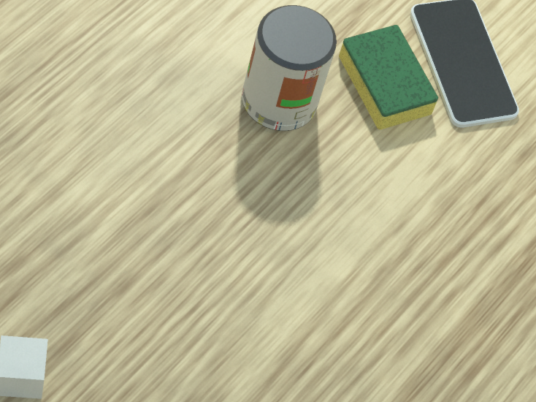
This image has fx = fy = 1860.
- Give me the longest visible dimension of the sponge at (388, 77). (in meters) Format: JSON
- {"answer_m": 0.1}
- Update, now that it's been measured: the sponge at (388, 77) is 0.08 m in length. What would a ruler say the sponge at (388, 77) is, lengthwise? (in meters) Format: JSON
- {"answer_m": 0.08}
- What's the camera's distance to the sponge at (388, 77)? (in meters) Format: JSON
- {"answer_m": 1.45}
